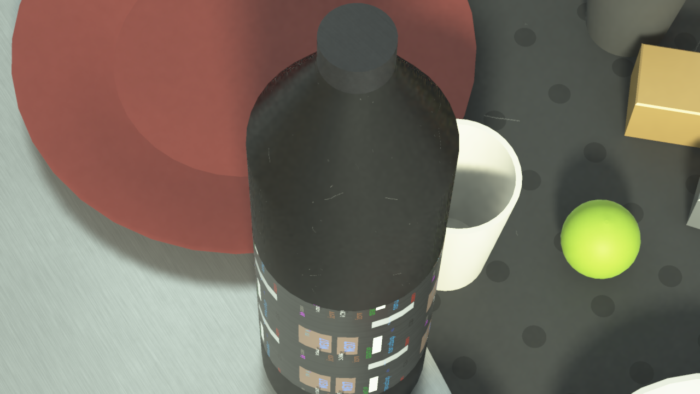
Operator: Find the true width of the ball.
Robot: Something like 1.7 in.
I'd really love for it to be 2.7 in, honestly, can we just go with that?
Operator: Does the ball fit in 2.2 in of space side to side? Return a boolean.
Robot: true
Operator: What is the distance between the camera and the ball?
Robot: I'd say 34.5 in.
